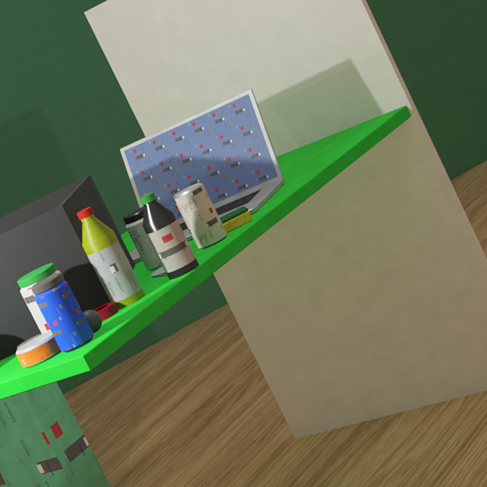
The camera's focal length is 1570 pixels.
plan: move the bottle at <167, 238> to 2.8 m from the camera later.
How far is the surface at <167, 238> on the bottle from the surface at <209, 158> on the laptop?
It comes to 0.6 m.
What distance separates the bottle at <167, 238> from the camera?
It's 3 m away.
